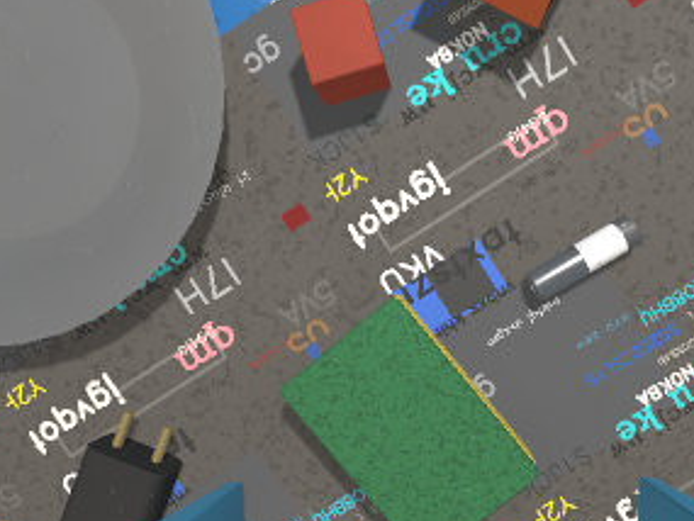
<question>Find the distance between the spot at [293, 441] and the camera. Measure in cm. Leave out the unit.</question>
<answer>25</answer>
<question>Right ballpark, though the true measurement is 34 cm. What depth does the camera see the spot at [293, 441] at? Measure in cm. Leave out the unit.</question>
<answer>34</answer>
